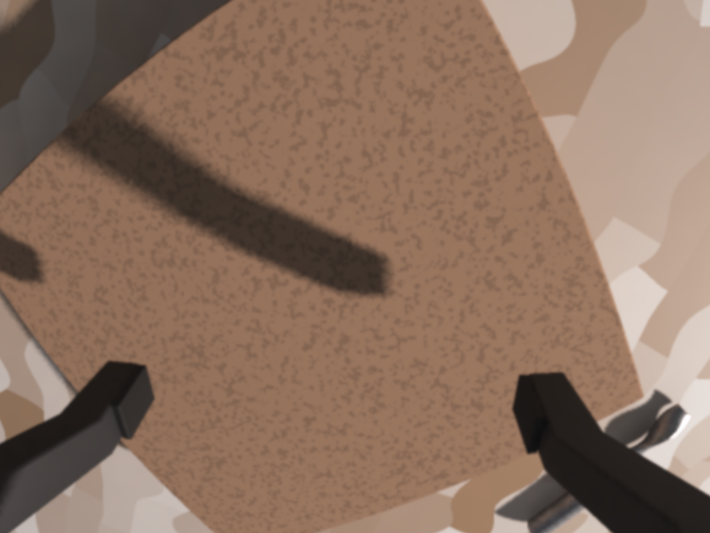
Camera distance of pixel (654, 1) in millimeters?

~120 mm.

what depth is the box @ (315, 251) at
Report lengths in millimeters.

~122 mm.

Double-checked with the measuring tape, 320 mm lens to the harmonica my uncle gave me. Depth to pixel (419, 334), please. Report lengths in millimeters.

~129 mm.

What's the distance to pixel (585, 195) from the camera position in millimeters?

~146 mm.

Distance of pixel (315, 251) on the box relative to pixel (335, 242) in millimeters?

~5 mm.

